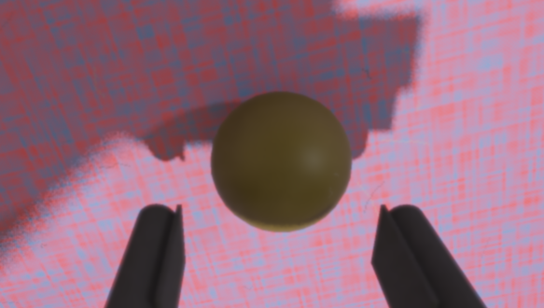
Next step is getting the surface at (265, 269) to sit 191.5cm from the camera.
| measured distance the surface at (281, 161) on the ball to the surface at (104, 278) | 9.9cm. |
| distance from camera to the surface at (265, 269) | 16.7cm. |
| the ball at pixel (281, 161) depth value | 10.7cm. |
